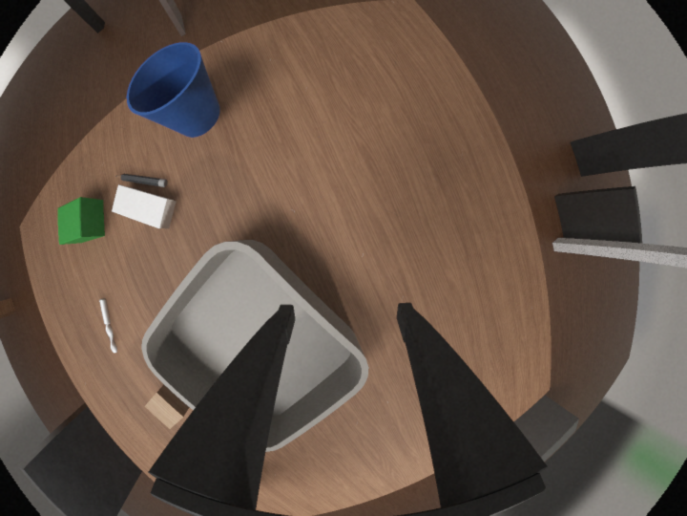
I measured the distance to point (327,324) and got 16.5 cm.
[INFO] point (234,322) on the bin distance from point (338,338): 10 cm.
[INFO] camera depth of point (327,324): 16.5 cm.
